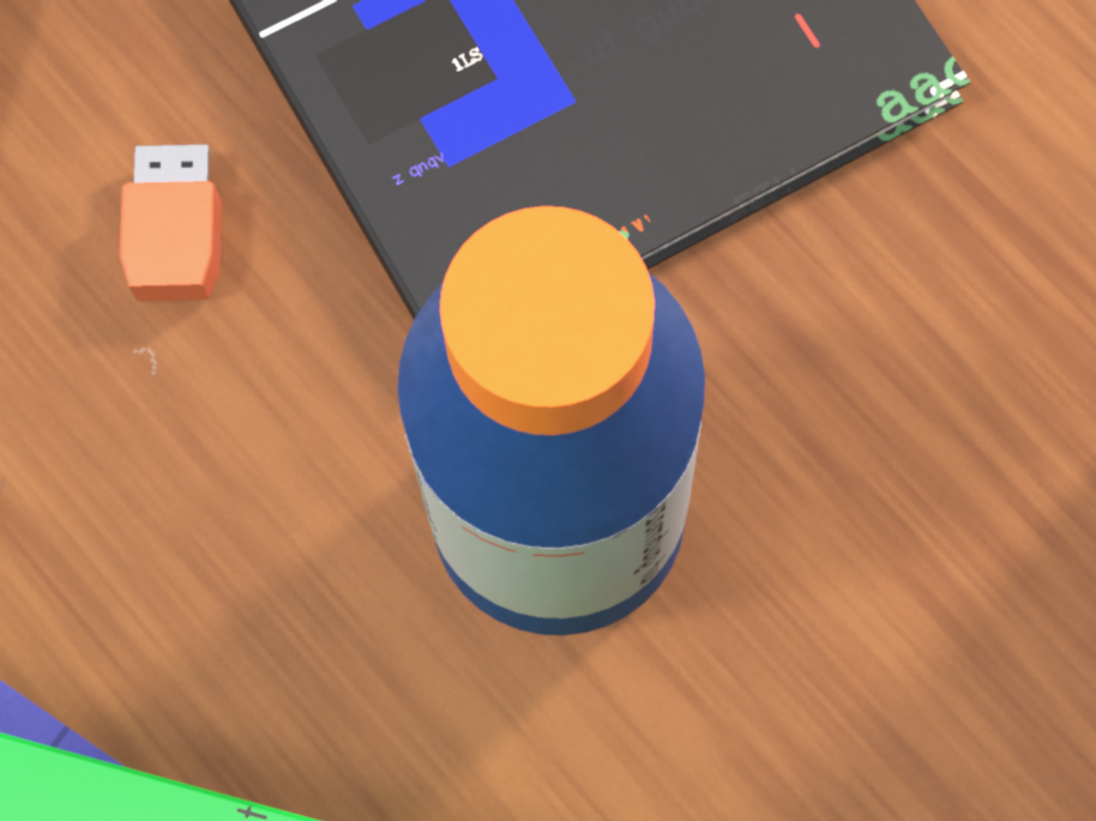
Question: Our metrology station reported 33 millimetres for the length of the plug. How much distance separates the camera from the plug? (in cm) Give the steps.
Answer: True span ≈ 3.3 cm, as given
Endpoints: (170, 145), (170, 300)
Span in pixels = 300 − 145 = 155 px
Focal length ≈ 2180 px
Depth = focal length × true span / span in pixels = 2180 × 3.3 / 155 = 46.4 cm
